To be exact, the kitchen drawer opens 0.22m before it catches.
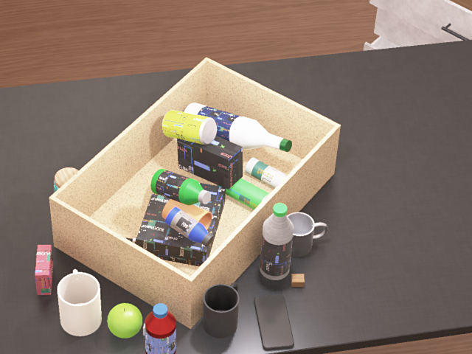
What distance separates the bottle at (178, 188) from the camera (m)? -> 2.93m
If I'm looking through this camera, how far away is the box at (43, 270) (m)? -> 2.91m
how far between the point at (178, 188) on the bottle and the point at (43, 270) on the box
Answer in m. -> 0.35m
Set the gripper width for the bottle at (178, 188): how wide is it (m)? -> 0.06m
